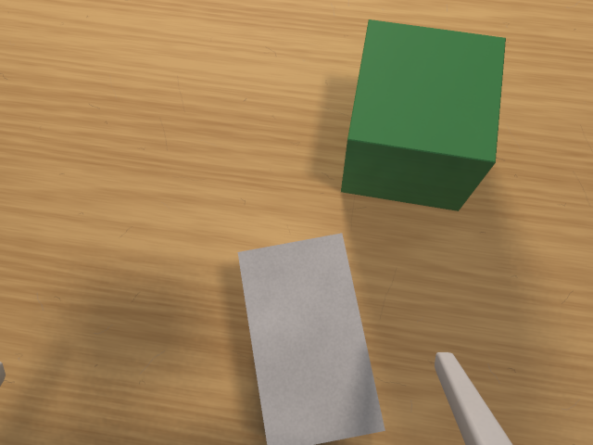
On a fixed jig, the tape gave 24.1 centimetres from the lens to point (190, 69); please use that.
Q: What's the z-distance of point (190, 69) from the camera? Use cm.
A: 24.1 centimetres.
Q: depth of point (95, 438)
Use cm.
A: 19.5 centimetres.
